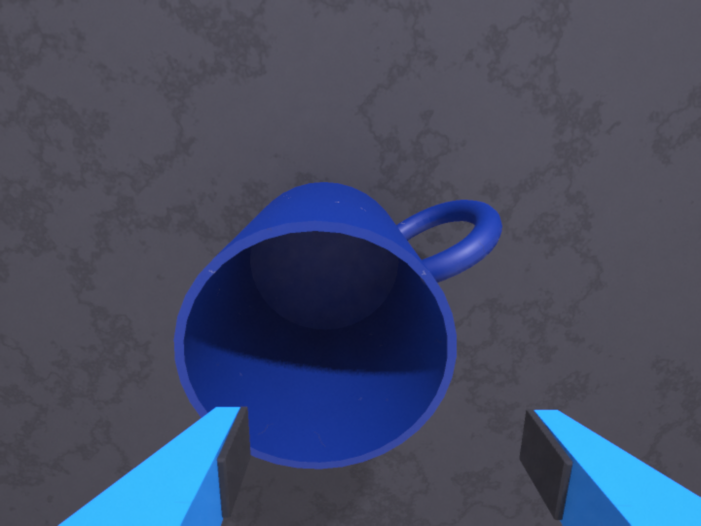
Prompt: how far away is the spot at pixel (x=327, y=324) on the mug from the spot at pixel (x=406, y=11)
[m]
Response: 0.173 m or so.

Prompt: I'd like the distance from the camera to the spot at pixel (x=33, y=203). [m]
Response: I'd say 0.207 m.

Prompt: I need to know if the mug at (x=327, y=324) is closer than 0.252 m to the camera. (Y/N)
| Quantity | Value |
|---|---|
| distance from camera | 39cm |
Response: N.

